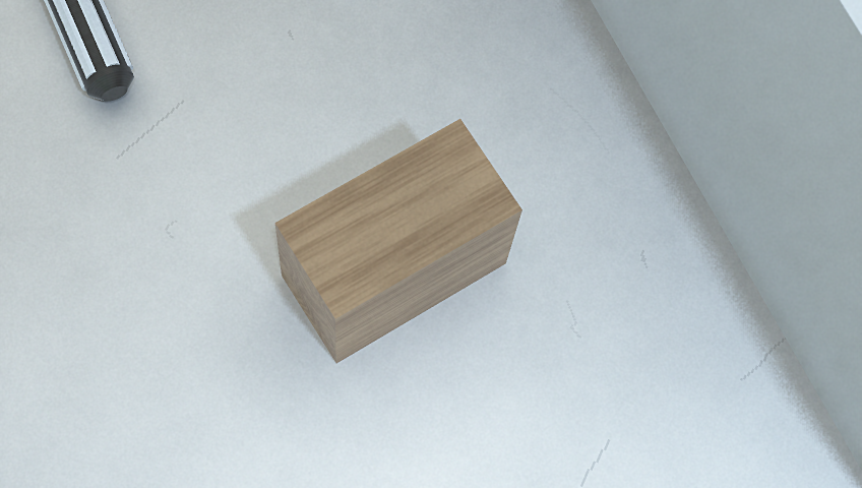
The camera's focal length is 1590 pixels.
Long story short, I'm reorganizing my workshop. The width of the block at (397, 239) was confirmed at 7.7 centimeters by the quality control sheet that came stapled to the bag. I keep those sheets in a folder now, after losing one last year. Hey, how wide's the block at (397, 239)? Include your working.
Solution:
Actual size ≈ 7.7 cm (your figure)
So the width is 7.7 cm.
